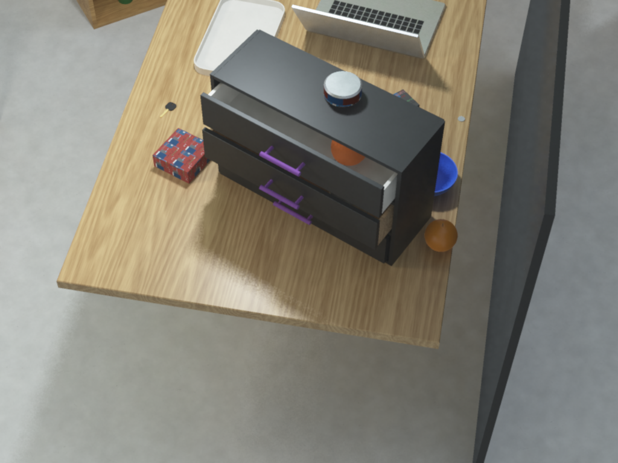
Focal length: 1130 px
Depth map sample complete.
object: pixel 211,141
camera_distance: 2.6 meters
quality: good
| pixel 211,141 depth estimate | 2.6 meters. |
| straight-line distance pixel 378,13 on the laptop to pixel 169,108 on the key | 0.66 meters. |
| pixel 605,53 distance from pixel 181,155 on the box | 1.87 meters. |
